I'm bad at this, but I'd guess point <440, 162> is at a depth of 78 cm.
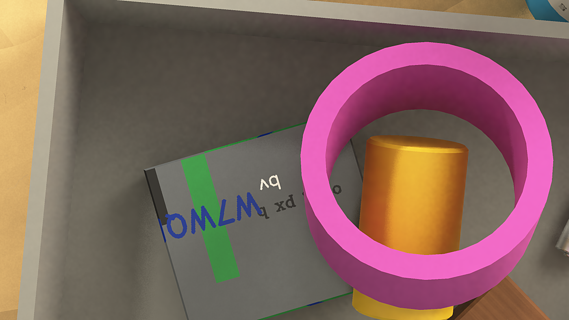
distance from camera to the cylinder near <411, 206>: 58.1 cm
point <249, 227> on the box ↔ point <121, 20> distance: 10.8 cm
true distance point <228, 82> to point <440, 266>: 16.4 cm
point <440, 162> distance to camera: 58 cm
